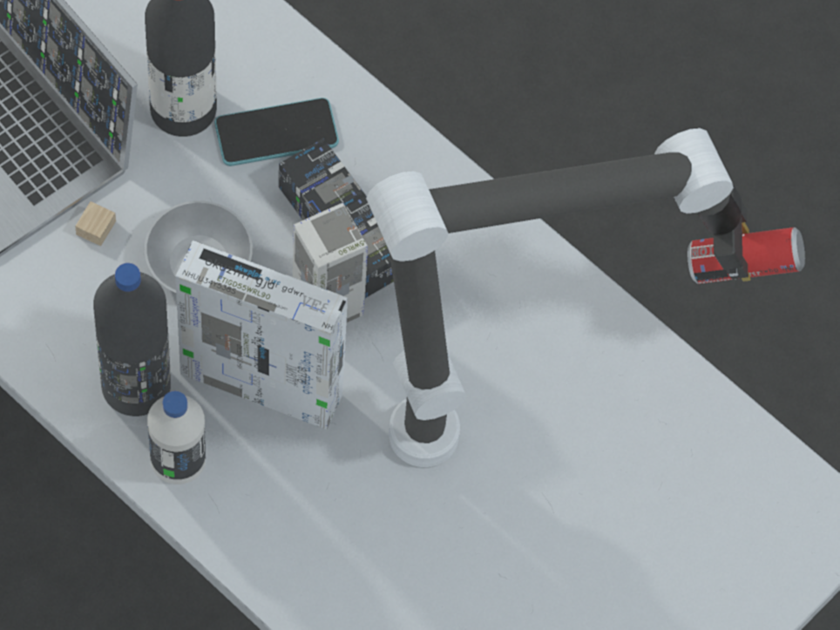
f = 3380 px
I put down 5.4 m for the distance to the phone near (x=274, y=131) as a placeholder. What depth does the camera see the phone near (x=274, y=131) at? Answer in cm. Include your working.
True size ≈ 15.3 cm
Edges: (219, 141), (334, 121)
Size in pixels = √((334 − 219)² + (141 − 121)²) = 117 px
Distance from the camera = focal length × true size ÷ size in pixels = 3380 × 15.3 ÷ 117 = 442.0 cm
